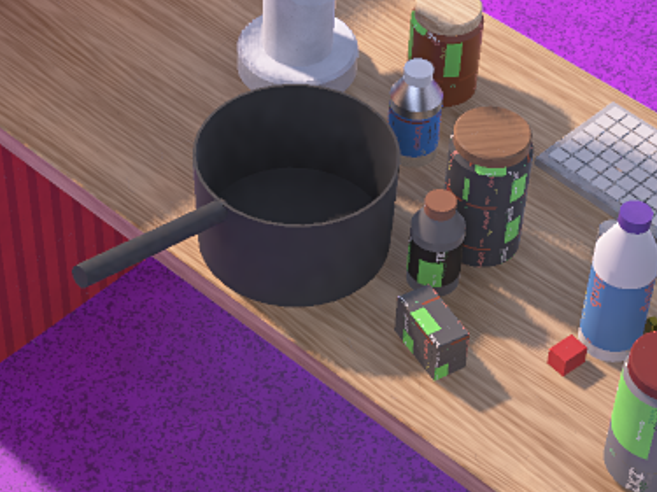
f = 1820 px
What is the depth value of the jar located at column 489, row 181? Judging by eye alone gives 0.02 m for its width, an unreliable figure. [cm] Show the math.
Physical size ~ 7.7 cm
Endpoints: (446, 182), (526, 191)
Size in pixels = sqrt((526 - 446)**2 + (191 - 182)**2) = 81 px
Depth = focal length * physical size / size in pixels = 1820 * 7.7 / 81 = 173.0 cm
